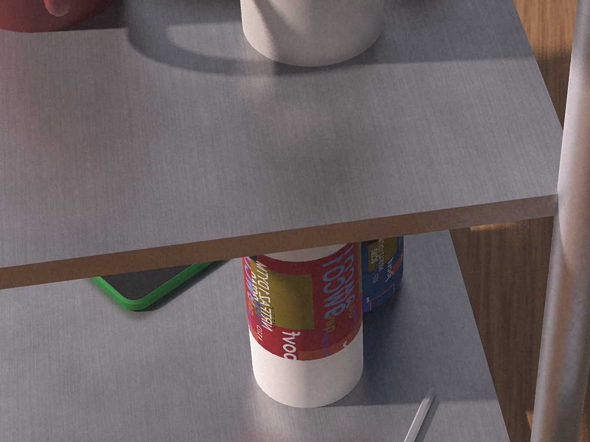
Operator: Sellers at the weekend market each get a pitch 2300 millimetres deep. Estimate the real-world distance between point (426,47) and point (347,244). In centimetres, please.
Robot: 13.9
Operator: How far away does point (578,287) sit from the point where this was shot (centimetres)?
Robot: 61.6
